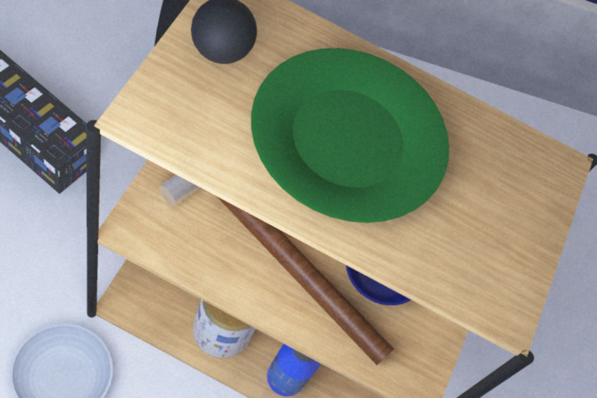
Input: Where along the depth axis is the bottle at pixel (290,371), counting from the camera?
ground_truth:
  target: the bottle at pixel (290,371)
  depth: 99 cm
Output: It's 99 cm, as stated.
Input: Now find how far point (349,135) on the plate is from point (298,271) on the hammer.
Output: Straight line: 20.2 cm.
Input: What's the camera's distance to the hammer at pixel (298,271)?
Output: The depth is 88.8 cm.
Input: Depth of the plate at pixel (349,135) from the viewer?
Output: That's 74.1 cm.
